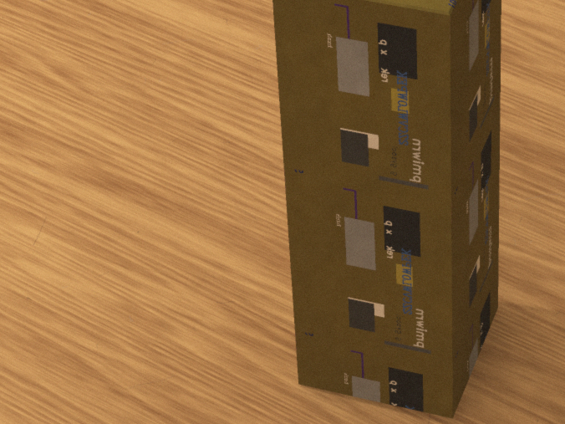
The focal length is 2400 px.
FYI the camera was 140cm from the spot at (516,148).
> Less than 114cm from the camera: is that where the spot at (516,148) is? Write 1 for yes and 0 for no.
0
